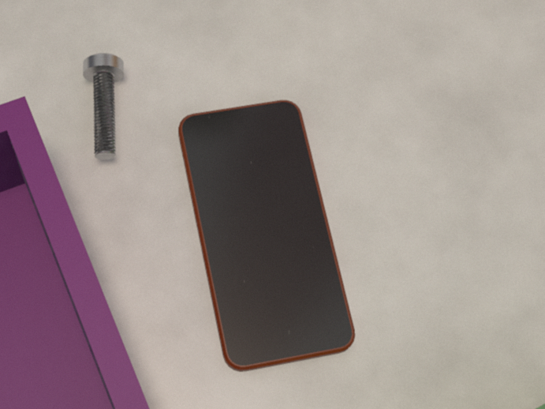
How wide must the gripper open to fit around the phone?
0.07 m
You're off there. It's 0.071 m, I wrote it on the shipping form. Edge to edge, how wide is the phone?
0.071 m
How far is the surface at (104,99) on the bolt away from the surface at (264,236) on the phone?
0.116 m
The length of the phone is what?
0.147 m
